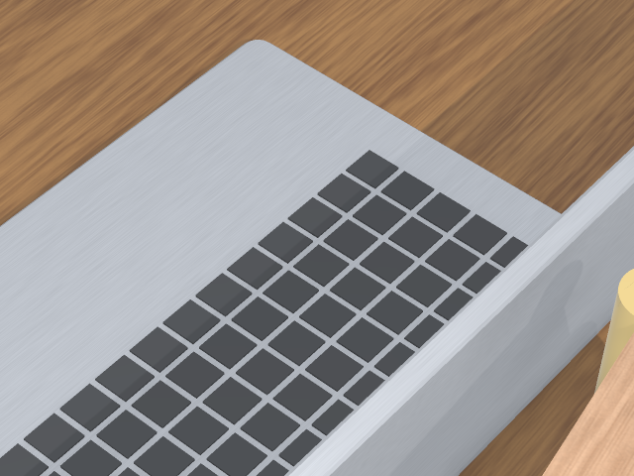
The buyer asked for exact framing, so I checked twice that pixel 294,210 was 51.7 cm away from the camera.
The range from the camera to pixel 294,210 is 51.7 cm.
